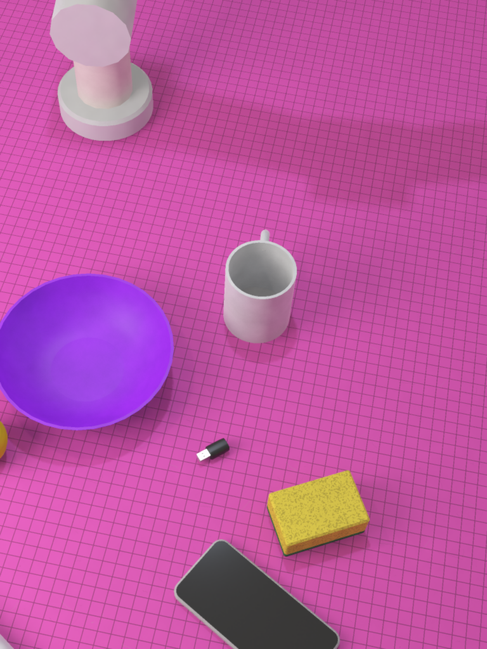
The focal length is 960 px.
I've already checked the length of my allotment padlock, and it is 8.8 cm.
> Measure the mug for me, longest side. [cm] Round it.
12 cm
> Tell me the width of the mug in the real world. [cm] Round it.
7 cm
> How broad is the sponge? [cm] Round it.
6 cm
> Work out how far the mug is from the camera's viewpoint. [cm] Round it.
109 cm
